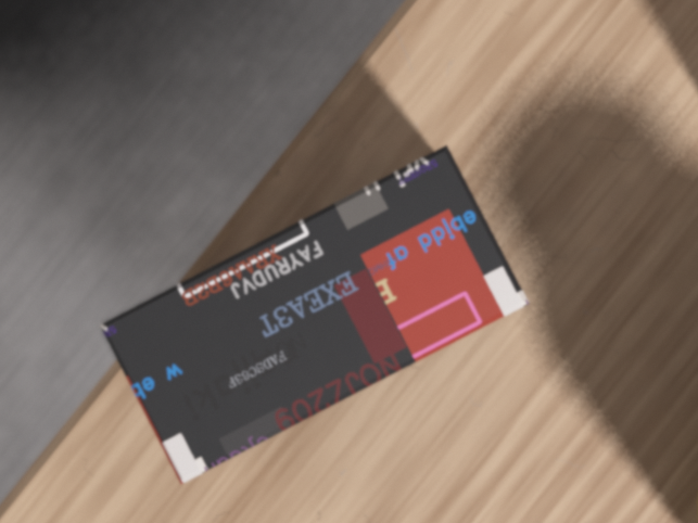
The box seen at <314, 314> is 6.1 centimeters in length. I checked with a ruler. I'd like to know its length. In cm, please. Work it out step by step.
Real size = 6.1 cm (from the question)
There's nothing to calculate: the length is 6.1 cm.
